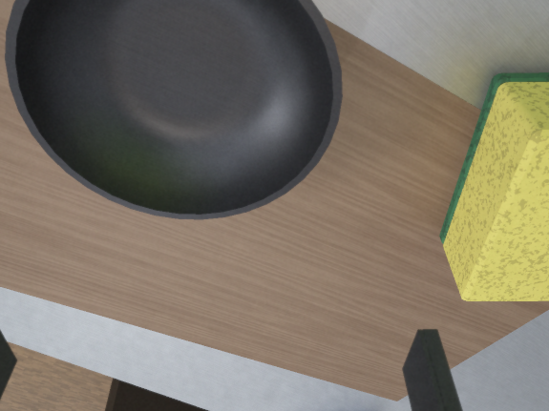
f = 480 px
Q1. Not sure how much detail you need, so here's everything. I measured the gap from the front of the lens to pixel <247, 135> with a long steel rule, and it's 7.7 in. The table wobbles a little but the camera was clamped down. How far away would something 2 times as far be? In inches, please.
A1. 15.4 in.

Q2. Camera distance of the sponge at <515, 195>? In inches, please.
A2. 6.9 in.

